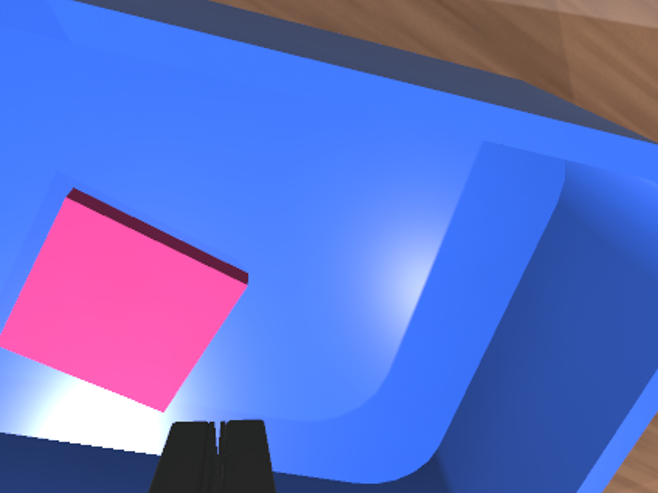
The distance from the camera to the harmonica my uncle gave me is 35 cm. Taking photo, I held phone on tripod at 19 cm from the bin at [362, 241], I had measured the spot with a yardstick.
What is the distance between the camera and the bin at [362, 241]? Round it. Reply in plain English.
The camera sees the bin at [362, 241] at a depth of 19 cm.
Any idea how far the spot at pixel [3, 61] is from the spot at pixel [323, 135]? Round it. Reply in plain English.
From the spot at pixel [3, 61] to the spot at pixel [323, 135] it is 9 cm.
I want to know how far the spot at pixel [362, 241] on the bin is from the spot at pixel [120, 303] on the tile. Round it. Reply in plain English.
The straight-line distance between the spot at pixel [362, 241] on the bin and the spot at pixel [120, 303] on the tile is 8 cm.
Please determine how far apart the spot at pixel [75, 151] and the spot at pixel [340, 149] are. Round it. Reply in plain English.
The spot at pixel [75, 151] and the spot at pixel [340, 149] are 8 cm apart.
